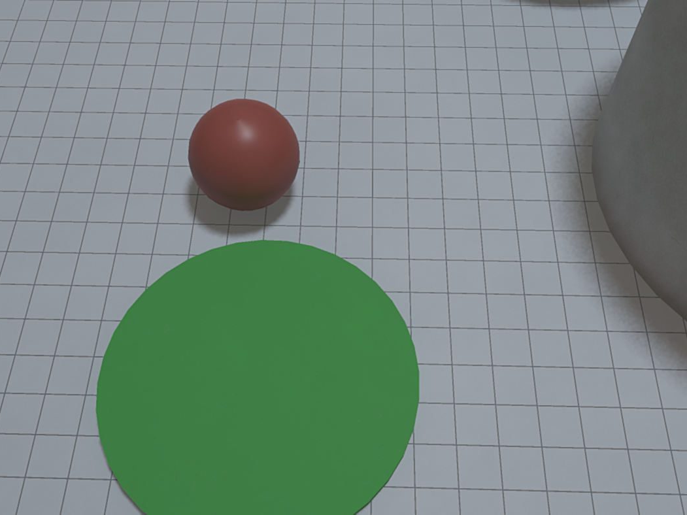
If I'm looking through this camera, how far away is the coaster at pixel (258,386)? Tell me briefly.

Roughly 0.227 m.

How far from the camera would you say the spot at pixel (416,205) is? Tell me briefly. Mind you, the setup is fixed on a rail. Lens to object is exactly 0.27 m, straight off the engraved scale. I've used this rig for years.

The depth is 0.27 m.

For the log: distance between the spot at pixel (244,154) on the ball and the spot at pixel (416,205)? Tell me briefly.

It comes to 0.071 m.

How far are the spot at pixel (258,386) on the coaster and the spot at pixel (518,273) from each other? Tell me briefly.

I get 0.101 m.

